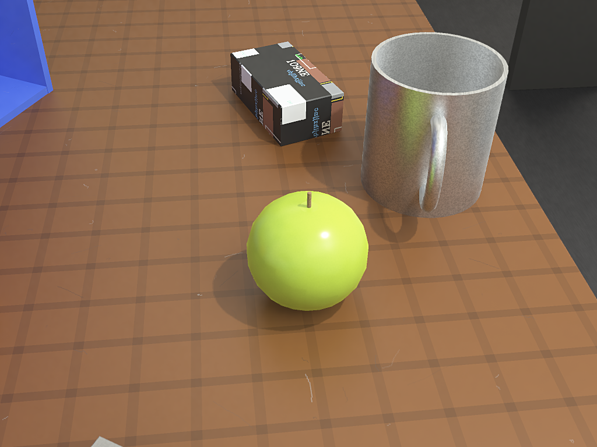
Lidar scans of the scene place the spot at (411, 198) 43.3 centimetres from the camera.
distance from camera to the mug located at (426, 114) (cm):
39.5
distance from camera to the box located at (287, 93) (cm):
49.1
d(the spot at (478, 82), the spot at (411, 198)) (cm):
8.6
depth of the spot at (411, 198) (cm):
43.3
